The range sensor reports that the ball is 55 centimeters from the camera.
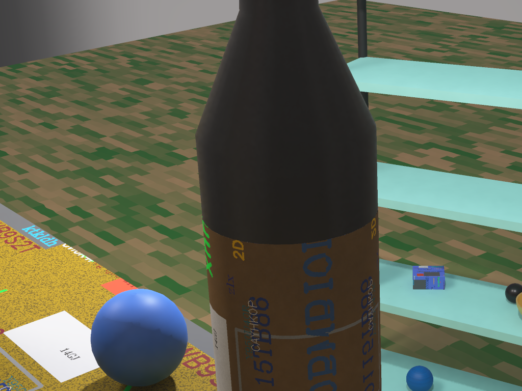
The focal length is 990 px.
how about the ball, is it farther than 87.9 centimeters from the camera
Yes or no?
no
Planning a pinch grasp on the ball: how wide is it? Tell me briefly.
5.5 centimeters
